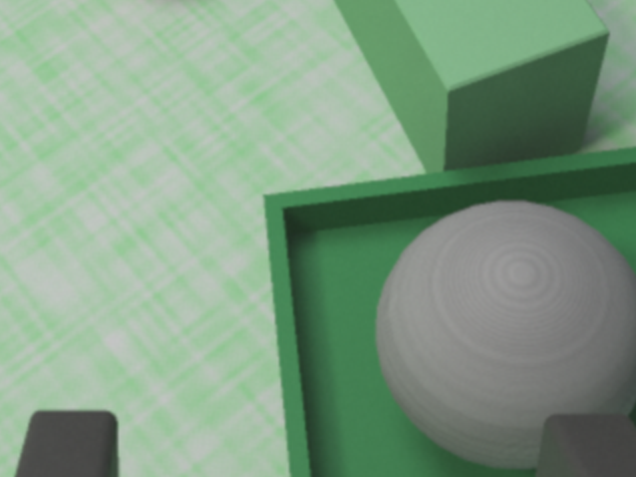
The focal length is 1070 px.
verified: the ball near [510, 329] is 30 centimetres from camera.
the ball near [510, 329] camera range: 30 centimetres
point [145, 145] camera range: 44 centimetres
